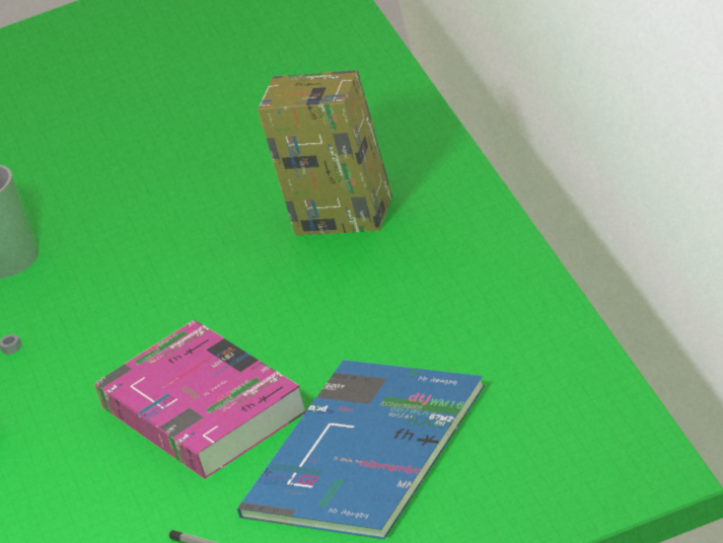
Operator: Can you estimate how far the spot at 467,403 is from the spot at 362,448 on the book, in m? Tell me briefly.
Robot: approx 0.1 m
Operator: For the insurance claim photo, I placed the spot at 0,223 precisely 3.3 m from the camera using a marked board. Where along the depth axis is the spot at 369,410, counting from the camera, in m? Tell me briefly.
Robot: Depth: 3 m.
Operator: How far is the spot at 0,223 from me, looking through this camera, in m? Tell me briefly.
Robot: According to the information above, 3.3 m.
